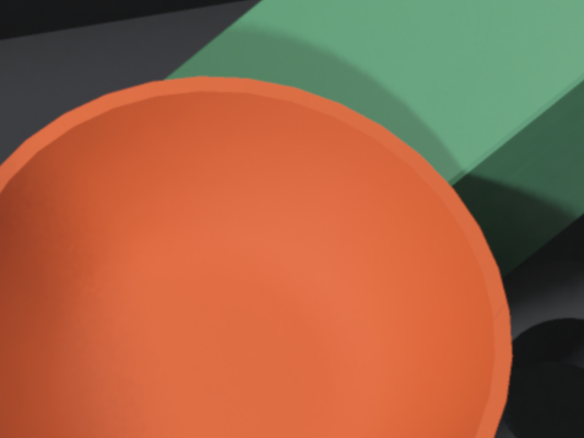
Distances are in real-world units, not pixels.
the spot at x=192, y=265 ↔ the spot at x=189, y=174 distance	17 mm
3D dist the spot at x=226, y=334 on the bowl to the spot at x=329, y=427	26 mm
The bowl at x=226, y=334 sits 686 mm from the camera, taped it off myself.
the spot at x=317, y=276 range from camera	693 mm
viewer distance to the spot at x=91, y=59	831 mm
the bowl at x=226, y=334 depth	686 mm
